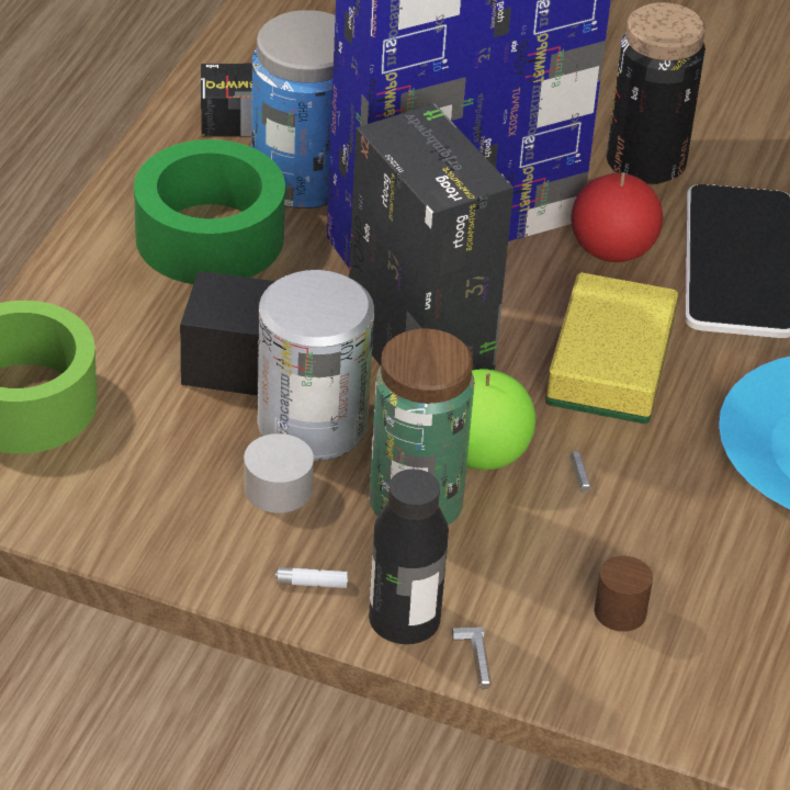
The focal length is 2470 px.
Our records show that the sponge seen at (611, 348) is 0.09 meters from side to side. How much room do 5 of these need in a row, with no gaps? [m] 0.45 meters.
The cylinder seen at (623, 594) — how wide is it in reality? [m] Approximately 0.04 meters.
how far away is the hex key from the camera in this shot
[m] Approximately 1.89 meters.
